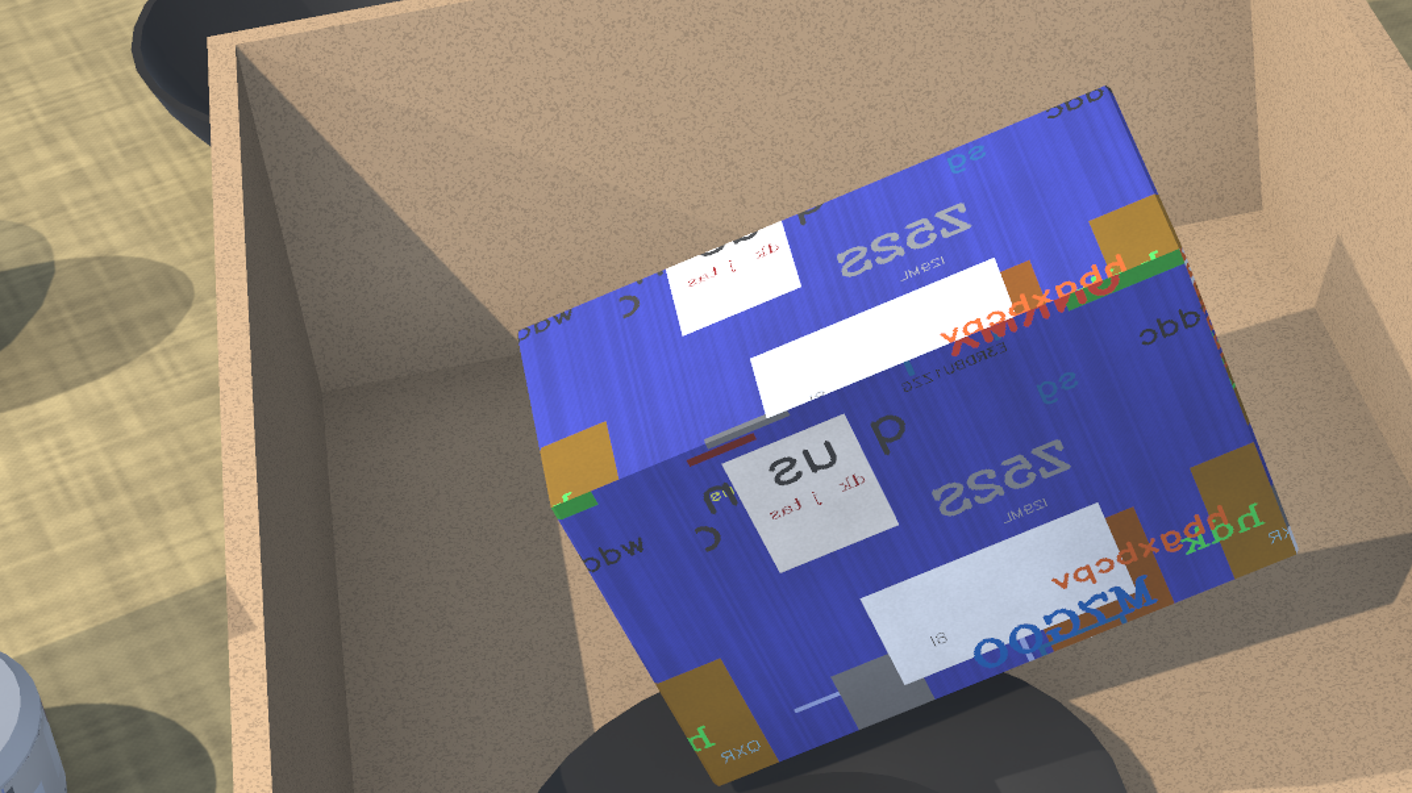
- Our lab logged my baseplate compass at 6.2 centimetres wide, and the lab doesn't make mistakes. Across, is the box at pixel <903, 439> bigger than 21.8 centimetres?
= Nope
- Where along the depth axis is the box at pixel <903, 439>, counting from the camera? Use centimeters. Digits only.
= 76.8
